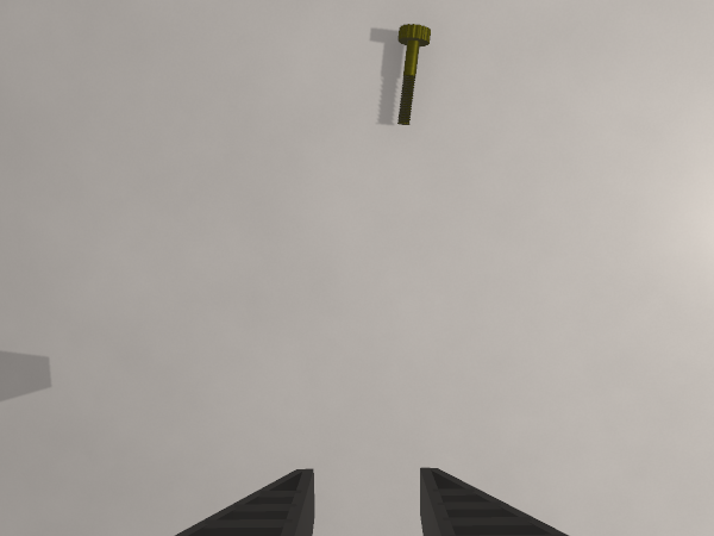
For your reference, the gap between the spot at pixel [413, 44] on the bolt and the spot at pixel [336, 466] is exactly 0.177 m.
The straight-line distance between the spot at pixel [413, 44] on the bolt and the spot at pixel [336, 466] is 0.177 m.
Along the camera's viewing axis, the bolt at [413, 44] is 0.195 m out.
